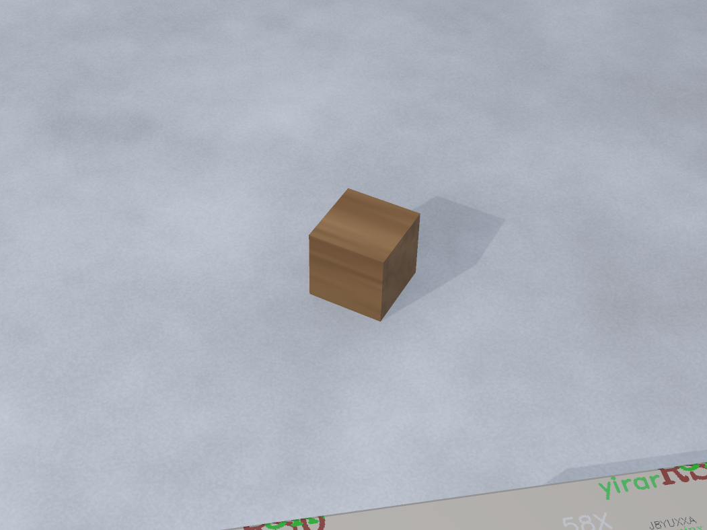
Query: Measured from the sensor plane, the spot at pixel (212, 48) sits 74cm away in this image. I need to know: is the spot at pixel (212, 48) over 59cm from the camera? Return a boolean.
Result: True
